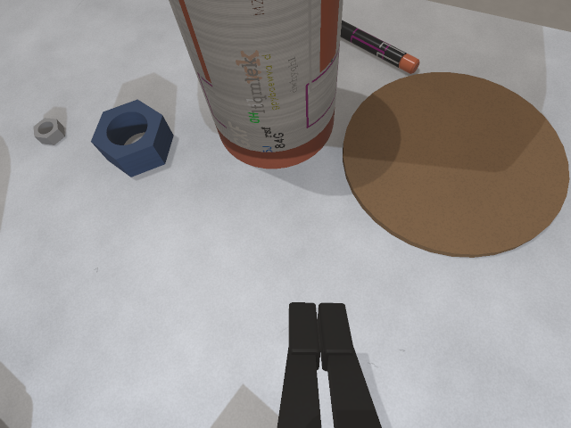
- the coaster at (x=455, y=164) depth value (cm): 17.9
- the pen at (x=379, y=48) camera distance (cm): 21
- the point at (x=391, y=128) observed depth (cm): 19
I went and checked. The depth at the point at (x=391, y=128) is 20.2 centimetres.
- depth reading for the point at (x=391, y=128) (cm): 20.2
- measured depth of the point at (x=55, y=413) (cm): 15.7
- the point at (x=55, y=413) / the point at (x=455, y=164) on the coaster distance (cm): 21.6
